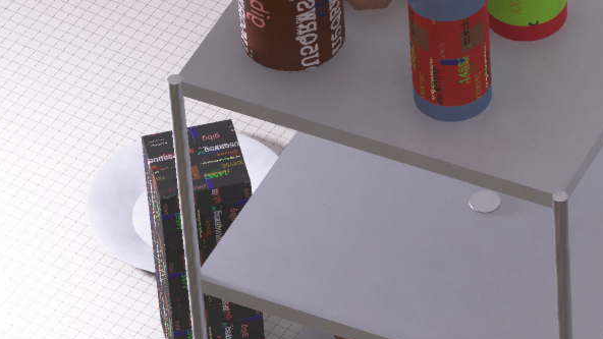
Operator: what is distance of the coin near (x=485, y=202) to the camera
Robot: 4.32 m
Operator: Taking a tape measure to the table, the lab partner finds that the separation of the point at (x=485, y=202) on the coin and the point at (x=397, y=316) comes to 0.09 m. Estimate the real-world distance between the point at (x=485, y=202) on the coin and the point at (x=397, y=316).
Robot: 0.09 m
